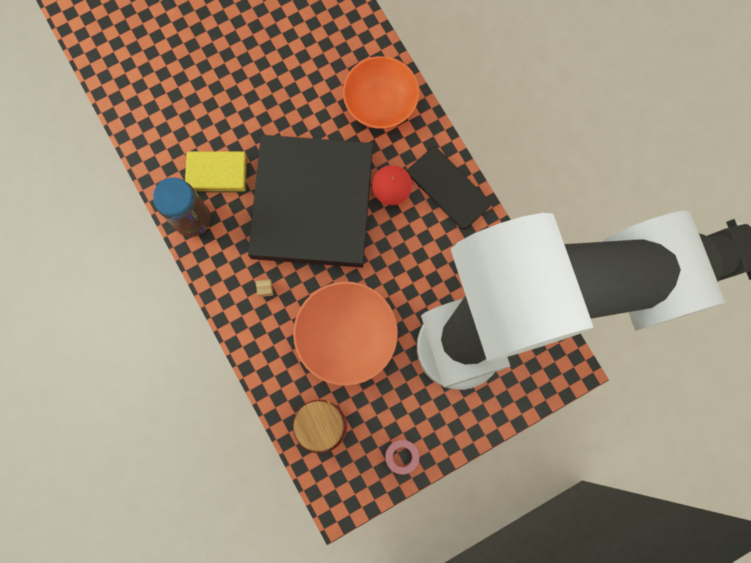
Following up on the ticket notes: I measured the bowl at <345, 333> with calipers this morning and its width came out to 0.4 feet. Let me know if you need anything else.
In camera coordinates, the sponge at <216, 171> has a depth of 3.3 feet.
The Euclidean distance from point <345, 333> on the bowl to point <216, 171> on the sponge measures 0.8 feet.
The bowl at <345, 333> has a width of 0.4 feet.
